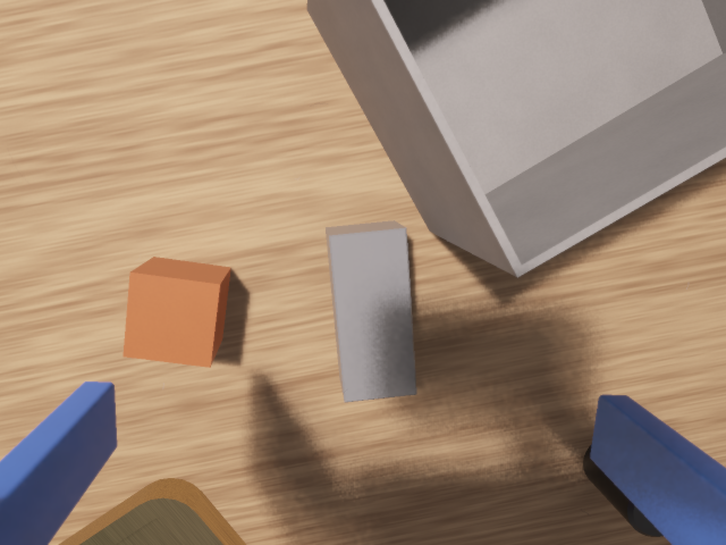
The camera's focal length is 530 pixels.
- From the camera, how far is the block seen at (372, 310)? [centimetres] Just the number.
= 17.8
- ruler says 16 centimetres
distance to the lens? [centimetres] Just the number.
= 16
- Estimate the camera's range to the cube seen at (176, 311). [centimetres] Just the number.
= 14.9
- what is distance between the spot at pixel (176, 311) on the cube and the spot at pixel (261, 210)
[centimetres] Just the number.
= 4.3
